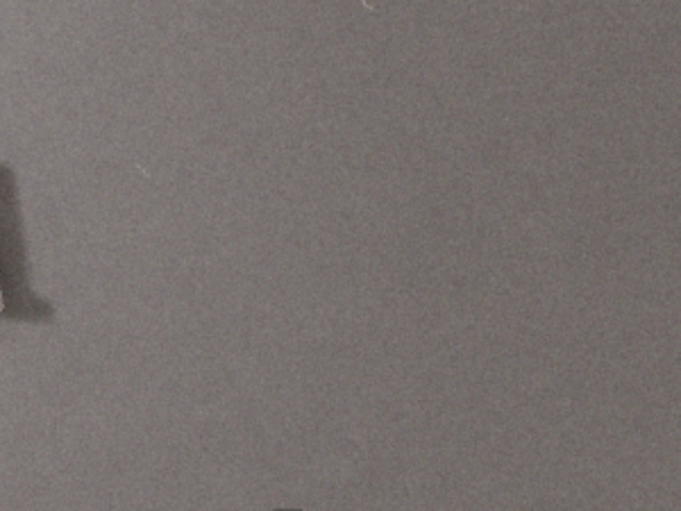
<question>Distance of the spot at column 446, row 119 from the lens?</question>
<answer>21.9 cm, roughly.</answer>
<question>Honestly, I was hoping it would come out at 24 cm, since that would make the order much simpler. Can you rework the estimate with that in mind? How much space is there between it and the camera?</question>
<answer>Somewhere near 21.9 cm.</answer>
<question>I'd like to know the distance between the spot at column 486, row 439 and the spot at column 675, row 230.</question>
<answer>approx 7.4 cm</answer>
